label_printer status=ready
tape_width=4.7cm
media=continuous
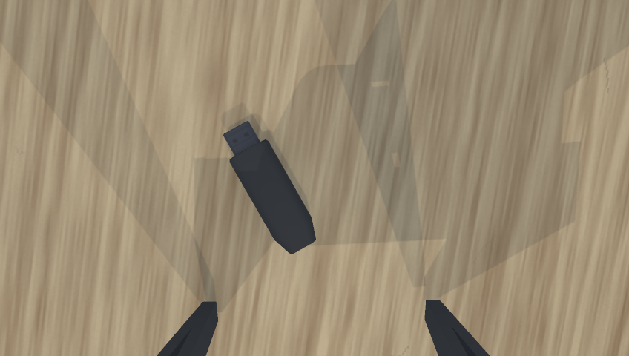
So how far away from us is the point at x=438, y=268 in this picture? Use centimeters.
11.9cm

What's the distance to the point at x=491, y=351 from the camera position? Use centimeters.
12.2cm

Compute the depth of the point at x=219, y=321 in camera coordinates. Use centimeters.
11.7cm

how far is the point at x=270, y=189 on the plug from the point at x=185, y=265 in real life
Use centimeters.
3.5cm

